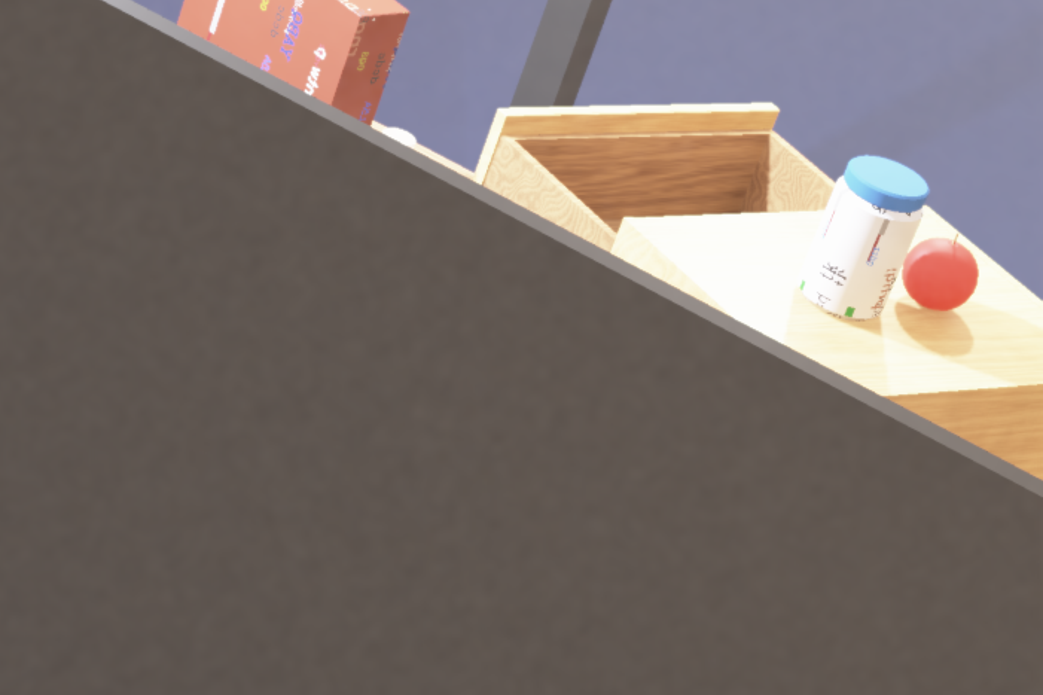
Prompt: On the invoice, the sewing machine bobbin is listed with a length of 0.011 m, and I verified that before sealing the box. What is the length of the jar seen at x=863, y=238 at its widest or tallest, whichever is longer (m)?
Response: About 0.13 m

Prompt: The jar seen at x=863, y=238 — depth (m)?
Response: About 3.02 m

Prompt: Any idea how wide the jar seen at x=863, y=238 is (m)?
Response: About 0.07 m

